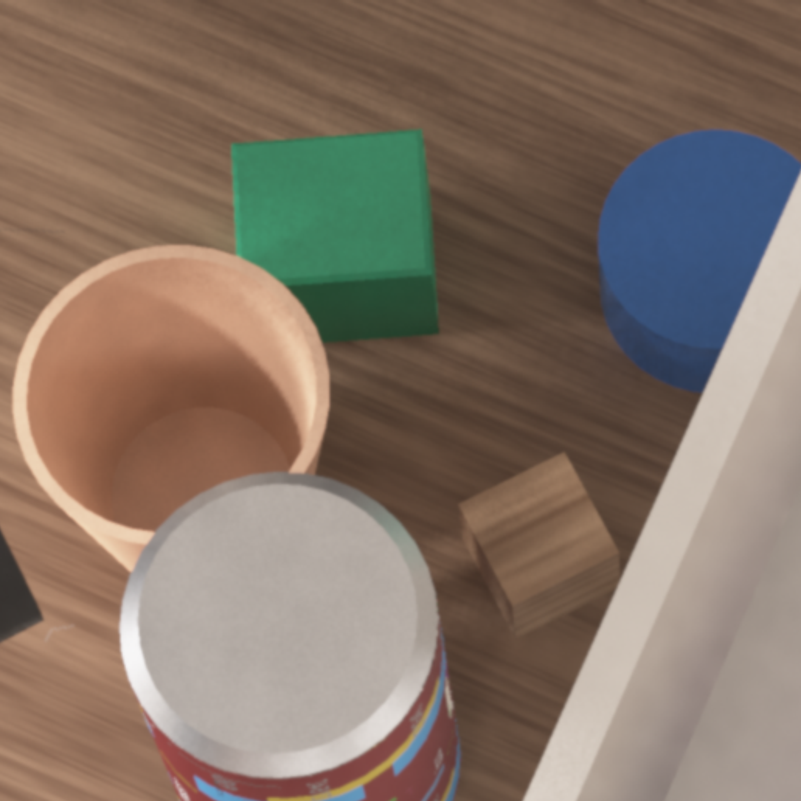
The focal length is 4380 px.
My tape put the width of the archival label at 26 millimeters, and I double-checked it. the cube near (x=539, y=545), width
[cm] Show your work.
Depth ≈ 100.5 cm
Opposite edges: (482, 574), (599, 515)
Apparent span = √((599 − 482)² + (574 − 515)²) = 131 px
Real span = depth × apparent span ÷ focal length = 100.5 × 131 ÷ 4380 = 3.0 cm
